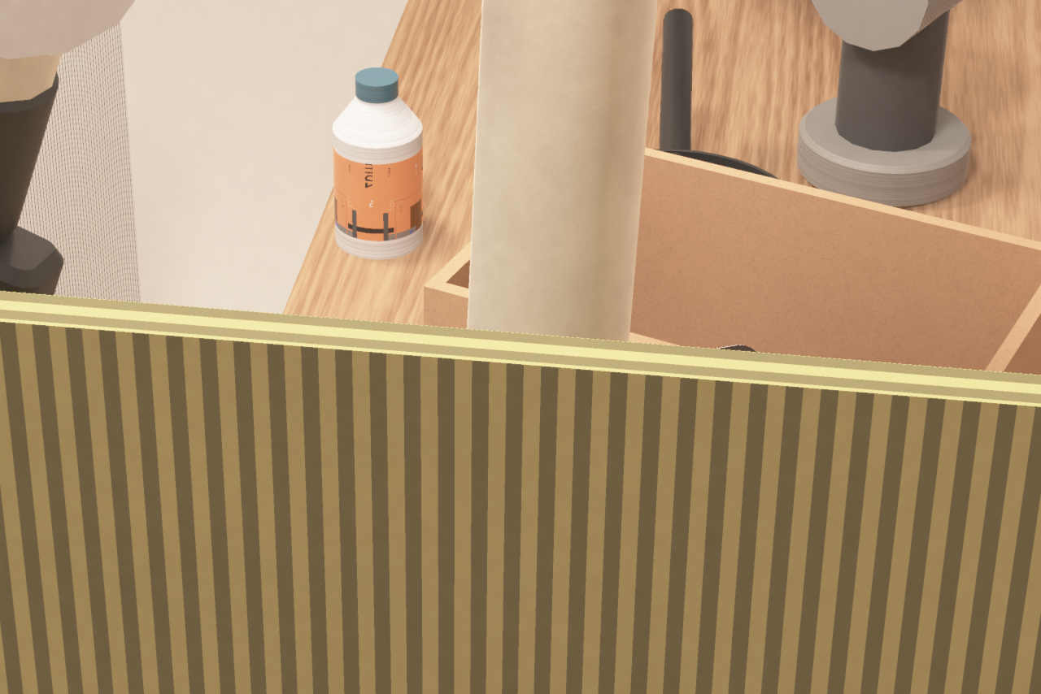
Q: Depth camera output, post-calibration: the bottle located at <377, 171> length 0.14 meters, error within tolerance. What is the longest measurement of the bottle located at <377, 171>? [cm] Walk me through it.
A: True span = 14.0 cm (as stated)
There's nothing to calculate: the length is 14.0 cm.
